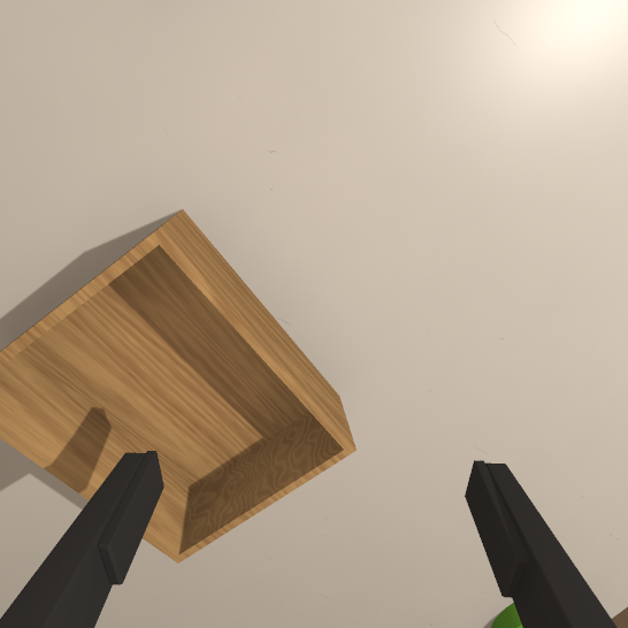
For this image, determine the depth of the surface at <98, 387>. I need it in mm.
About 234 mm.
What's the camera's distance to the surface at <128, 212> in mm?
About 202 mm.
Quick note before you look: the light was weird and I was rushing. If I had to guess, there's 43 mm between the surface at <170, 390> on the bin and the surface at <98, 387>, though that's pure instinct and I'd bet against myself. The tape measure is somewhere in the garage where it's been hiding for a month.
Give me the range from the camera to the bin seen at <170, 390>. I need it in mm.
About 240 mm.
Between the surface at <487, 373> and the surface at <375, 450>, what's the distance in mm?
About 92 mm.
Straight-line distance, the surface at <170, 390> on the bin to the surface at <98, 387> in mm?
About 40 mm.
